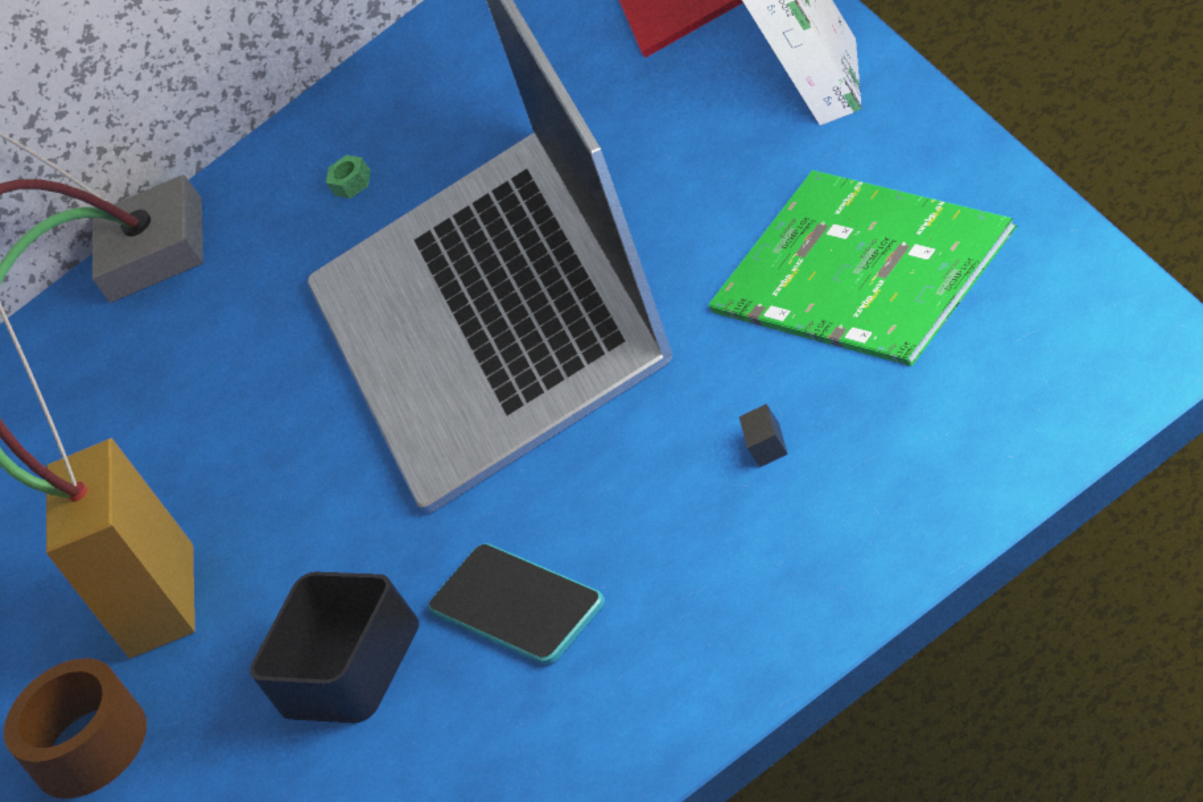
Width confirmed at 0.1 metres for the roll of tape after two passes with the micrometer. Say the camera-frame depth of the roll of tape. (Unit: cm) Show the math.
Real size = 10.0 cm (given)
Edge pixels: (25, 768), (125, 688)
Size in the image = sqrt((125 - 25)**2 + (768 - 688)**2) = 128 px
Focal length ~ 5900 px
Distance = focal length * real size / size in the image = 5900 * 10.0 / 128 = 460.9 cm
